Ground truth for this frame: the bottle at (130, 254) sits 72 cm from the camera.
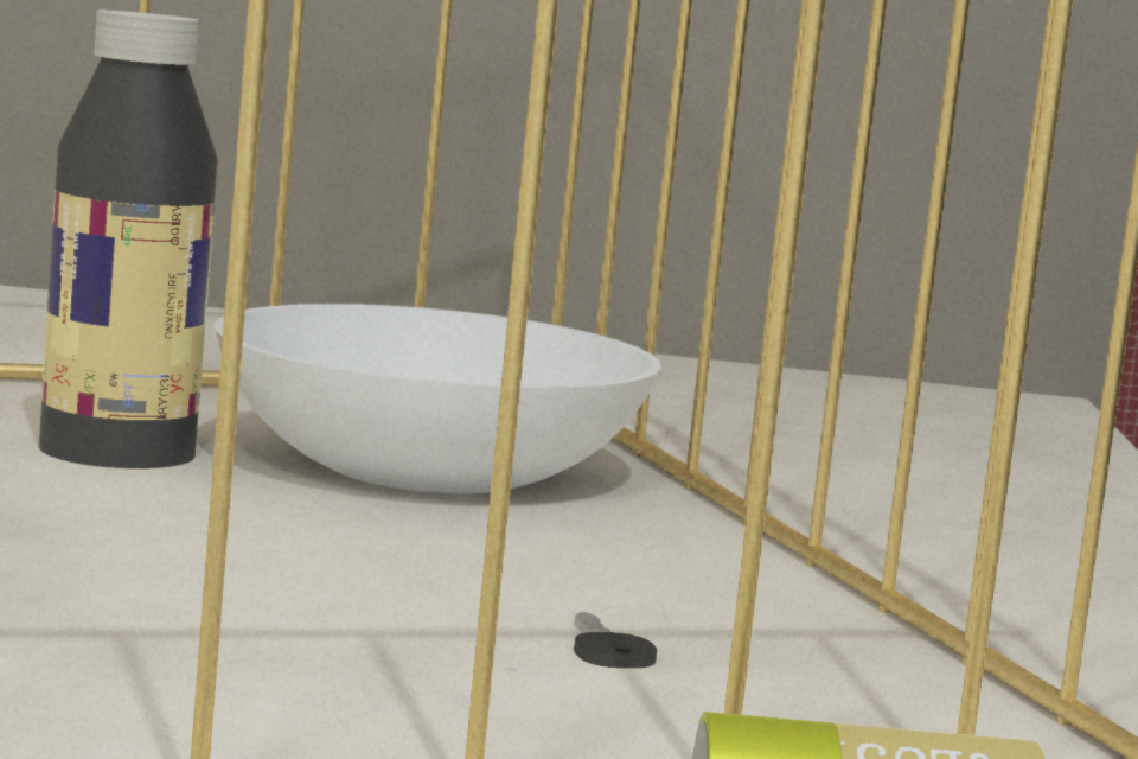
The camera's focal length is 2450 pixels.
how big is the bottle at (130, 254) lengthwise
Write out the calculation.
Depth = 72.0 cm, as given
Endpoints: (115, 468), (147, 13)
Size in the image = sqrt((147 - 115)^2 + (468 - 13)^2) = 456 px
Real size = depth * size in the image / focal length = 72.0 * 456 / 2450 = 13.4 cm
